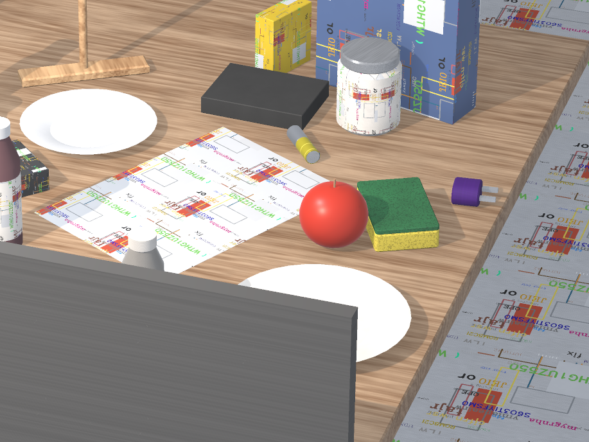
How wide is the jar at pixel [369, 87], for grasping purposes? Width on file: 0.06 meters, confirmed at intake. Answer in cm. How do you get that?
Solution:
Physical size: about 6.0 cm (as stated)
Answer: 6.0 cm
